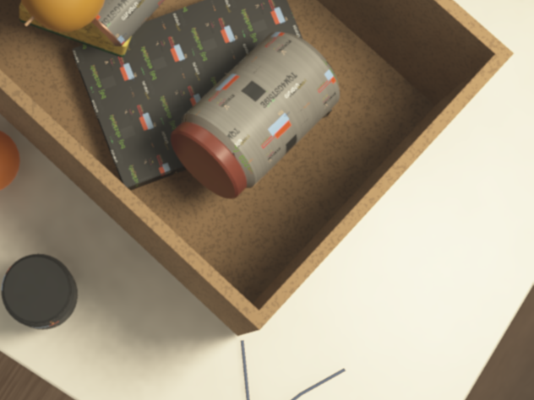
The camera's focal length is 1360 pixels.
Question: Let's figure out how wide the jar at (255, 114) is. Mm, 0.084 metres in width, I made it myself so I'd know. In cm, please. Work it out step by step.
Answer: Real span ≈ 8.4 cm (your figure)
Answer: 8.4 cm
